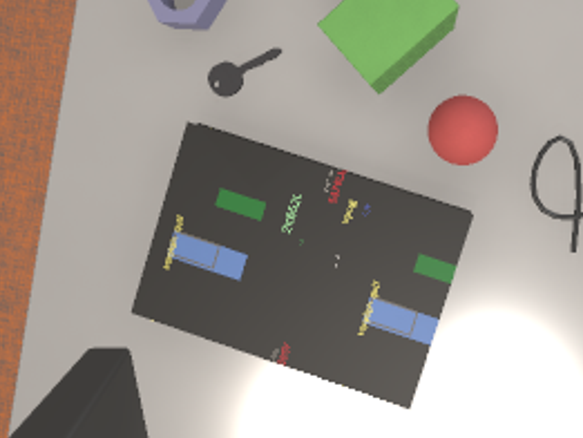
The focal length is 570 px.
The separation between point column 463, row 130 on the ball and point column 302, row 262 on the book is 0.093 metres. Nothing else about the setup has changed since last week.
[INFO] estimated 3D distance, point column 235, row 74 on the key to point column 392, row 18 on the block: 0.088 metres
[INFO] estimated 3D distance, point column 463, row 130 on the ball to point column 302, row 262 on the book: 0.093 metres
